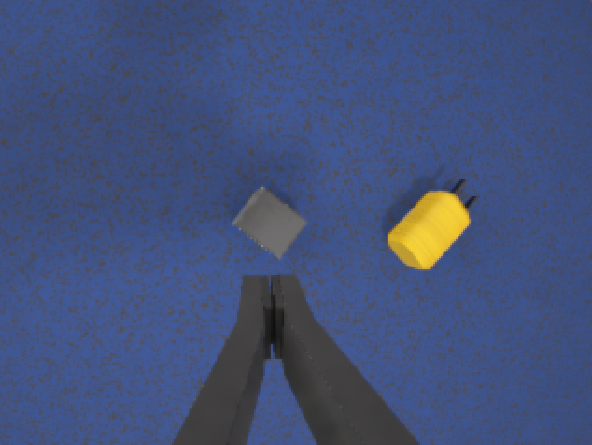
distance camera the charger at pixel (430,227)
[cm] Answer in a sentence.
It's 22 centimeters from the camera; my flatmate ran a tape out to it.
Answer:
In camera coordinates, the charger at pixel (430,227) has a depth of 22 centimeters.
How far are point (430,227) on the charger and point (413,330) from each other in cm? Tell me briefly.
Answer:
Point (430,227) on the charger and point (413,330) are 7.5 centimeters apart.
